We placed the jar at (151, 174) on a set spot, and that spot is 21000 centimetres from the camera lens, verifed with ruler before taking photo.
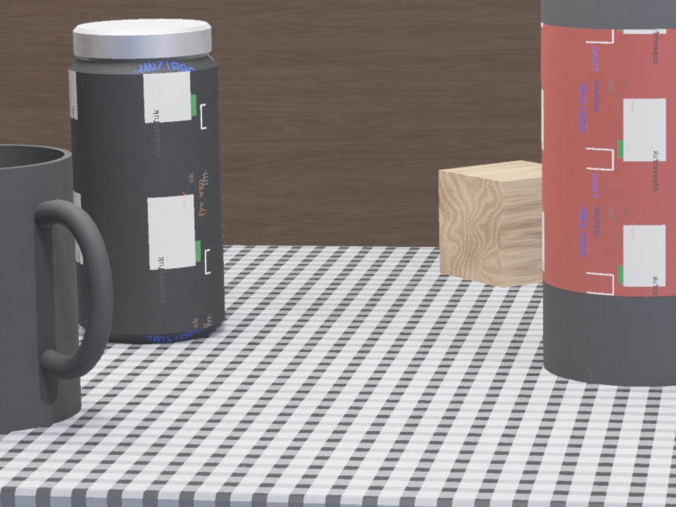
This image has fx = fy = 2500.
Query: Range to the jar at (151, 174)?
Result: 21000 centimetres can't be right. It looks like about 117.3 centimetres.
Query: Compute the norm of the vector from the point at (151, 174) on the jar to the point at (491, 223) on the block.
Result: 22.2 centimetres.
